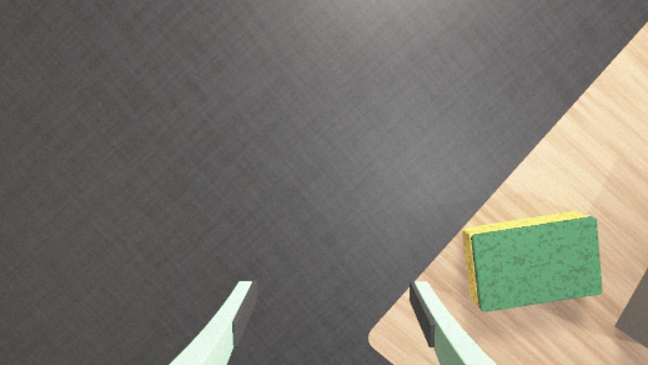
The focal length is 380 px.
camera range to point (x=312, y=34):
33.7 centimetres.
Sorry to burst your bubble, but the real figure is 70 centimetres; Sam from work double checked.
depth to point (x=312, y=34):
70 centimetres.
